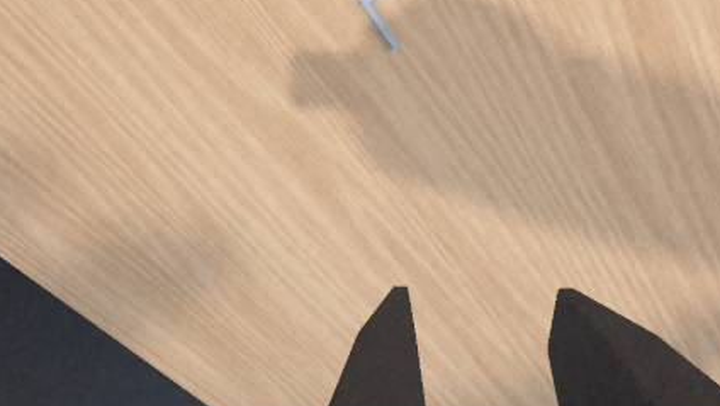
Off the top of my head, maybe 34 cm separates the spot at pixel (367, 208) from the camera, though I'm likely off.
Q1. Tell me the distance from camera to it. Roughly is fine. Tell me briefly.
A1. I'd estimate 39 cm.

